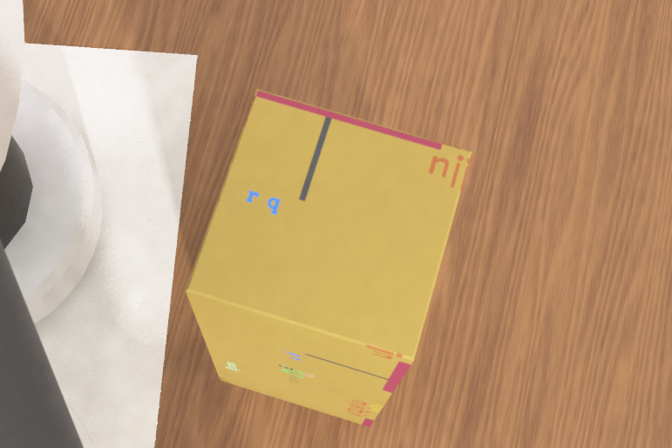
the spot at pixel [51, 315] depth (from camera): 52cm.
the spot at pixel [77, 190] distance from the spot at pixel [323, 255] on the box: 20cm.
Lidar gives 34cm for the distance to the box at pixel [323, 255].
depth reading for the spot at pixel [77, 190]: 50cm.
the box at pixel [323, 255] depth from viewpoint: 34cm.
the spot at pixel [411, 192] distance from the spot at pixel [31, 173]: 23cm.
